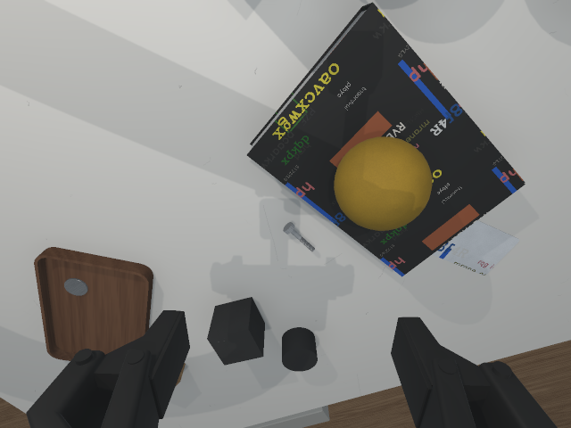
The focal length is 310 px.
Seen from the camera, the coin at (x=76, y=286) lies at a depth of 13.5 in.
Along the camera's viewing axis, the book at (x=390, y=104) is 9 in out.
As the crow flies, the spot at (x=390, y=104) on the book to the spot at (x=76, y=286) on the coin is 14.4 in.
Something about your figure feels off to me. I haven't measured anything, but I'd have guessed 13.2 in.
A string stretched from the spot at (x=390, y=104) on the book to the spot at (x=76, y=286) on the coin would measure 14.4 in.
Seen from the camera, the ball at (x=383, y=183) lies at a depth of 7.5 in.
